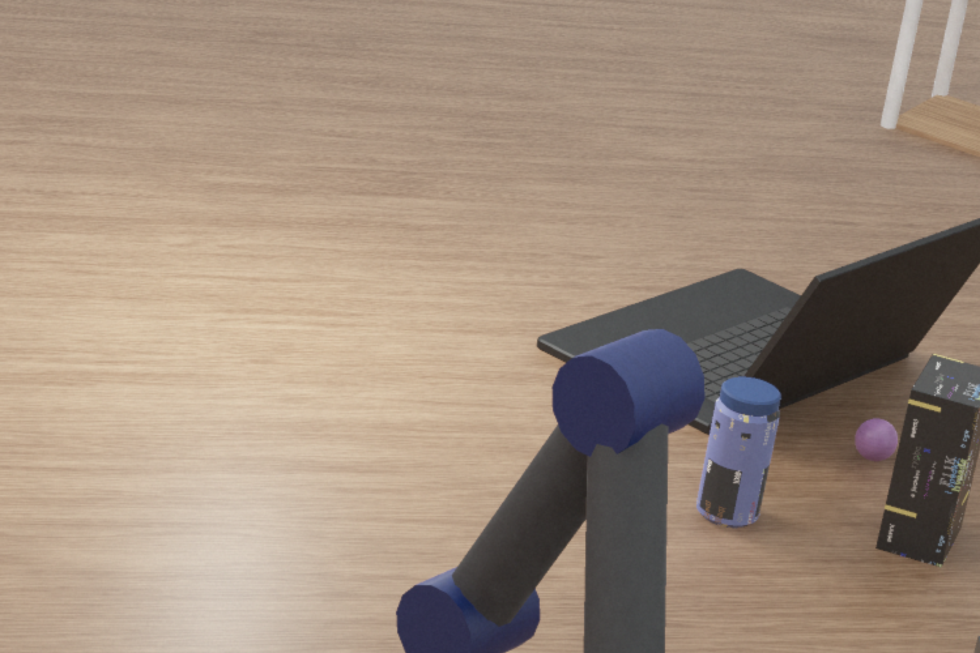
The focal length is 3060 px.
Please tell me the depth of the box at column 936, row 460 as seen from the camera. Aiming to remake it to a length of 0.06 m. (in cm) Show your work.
Physical span ≈ 19.1 cm
Edge pixels: (912, 558), (959, 360)
Apparent span = sqrt((959 - 912)^2 + (558 - 360)^2) = 204 px
Depth = focal length * physical span / apparent span = 3060 * 19.1 / 204 = 286.5 cm
